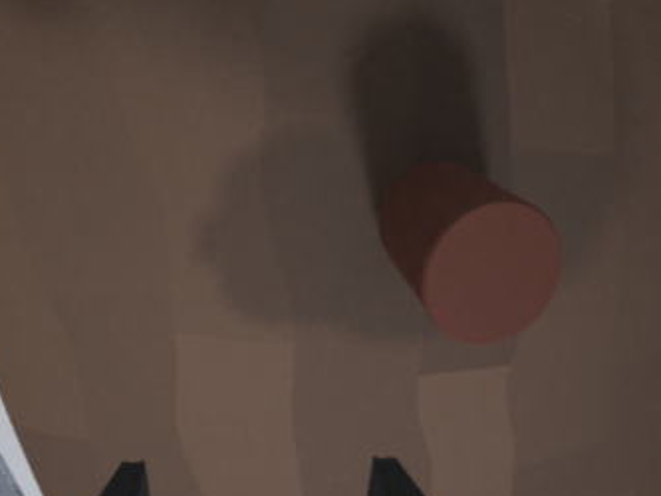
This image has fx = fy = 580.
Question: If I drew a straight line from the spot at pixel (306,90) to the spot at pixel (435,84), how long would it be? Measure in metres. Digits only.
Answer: 0.04

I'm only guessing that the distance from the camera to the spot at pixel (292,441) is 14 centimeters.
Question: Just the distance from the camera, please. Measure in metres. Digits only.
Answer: 0.207

